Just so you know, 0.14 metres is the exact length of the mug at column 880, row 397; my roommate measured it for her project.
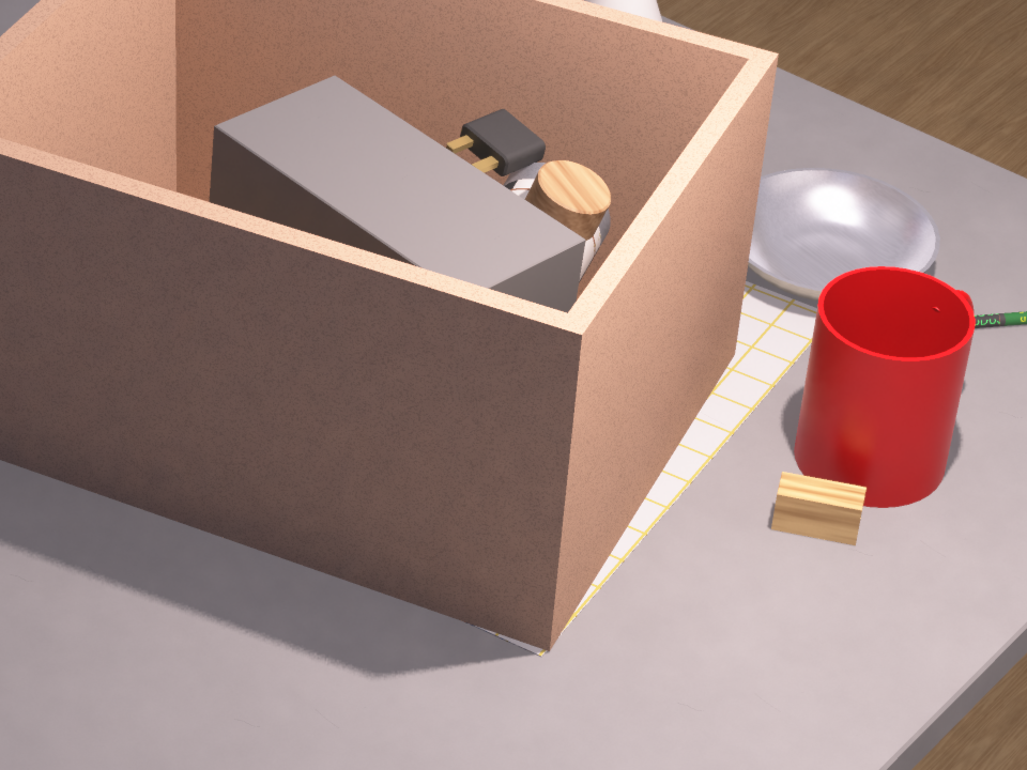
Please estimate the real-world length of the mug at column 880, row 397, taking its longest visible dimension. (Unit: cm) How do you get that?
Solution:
Physical size ~ 14.0 cm (from the question)
So the length is 14.0 cm.
